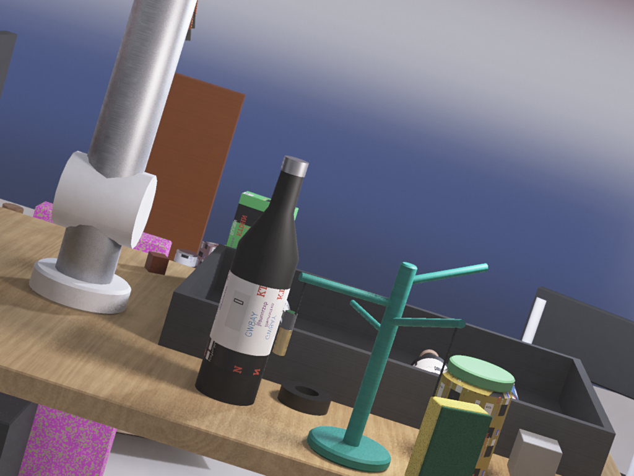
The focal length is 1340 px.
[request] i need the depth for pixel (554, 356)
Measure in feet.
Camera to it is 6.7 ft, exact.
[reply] 6.7 ft
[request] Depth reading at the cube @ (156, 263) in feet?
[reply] 6.8 ft
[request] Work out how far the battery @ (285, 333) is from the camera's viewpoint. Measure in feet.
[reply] 4.7 ft
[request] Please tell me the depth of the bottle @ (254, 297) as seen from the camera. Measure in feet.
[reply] 5 ft
